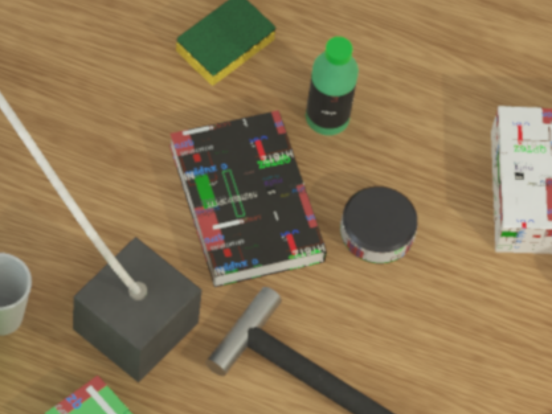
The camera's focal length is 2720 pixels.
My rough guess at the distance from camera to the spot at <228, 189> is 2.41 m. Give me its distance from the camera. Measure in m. 3.05 m
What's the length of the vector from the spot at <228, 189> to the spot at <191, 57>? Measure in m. 0.18 m
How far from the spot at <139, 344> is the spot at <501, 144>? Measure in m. 0.49 m
